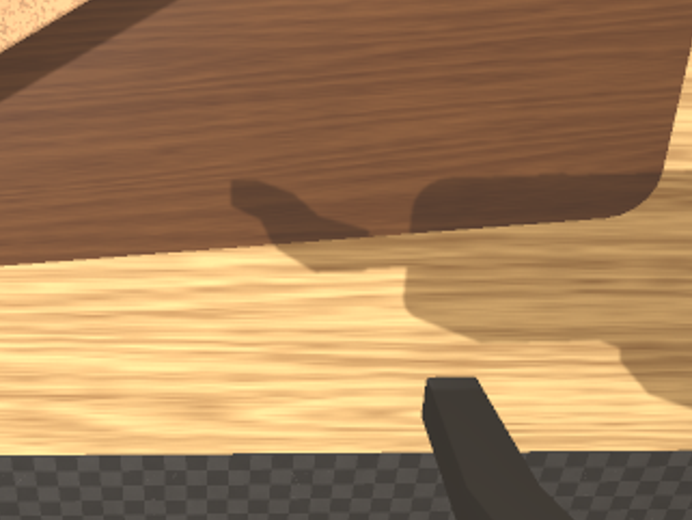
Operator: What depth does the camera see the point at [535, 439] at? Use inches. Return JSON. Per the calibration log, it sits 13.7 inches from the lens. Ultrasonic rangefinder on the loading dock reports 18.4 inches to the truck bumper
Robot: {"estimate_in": 13.7}
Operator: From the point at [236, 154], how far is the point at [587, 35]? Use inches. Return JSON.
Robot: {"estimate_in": 4.7}
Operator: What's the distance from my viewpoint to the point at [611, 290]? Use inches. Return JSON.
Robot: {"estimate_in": 12.1}
